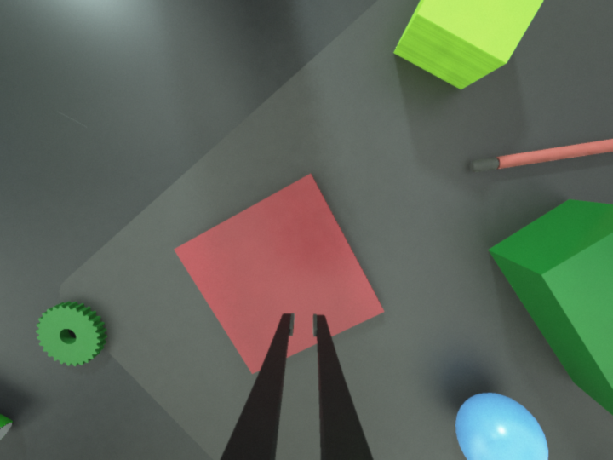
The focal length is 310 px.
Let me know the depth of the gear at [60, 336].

Somewhere near 216 mm.

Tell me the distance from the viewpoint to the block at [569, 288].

150 mm from the camera.

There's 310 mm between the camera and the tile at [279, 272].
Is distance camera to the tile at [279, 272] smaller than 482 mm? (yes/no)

Yes

